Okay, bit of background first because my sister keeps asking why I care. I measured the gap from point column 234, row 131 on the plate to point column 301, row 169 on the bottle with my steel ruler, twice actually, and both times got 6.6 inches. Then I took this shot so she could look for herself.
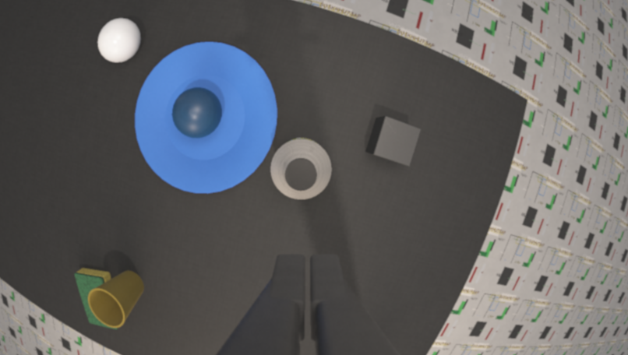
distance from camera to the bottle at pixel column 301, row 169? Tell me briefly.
11 inches from the camera.
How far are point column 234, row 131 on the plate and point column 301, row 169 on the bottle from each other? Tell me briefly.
It comes to 6.6 inches.
